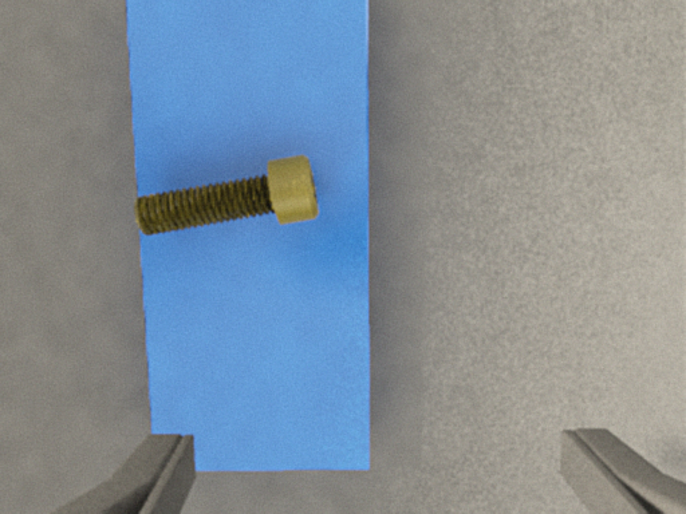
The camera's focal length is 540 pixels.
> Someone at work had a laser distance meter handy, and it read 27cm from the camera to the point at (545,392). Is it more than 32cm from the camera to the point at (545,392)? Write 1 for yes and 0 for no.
0
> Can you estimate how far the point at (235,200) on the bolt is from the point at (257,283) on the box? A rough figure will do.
4cm
